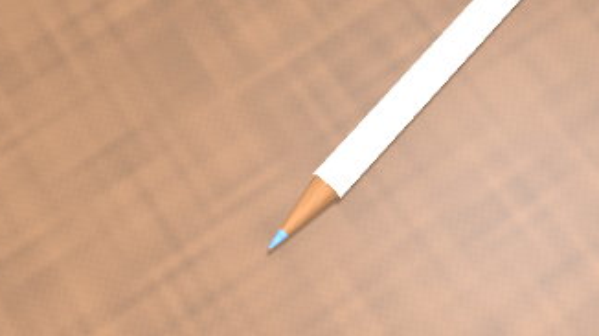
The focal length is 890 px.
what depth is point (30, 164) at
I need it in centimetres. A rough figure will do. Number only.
22

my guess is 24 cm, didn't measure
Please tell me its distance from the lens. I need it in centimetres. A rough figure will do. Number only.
22

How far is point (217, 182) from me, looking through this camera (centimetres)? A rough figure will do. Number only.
21

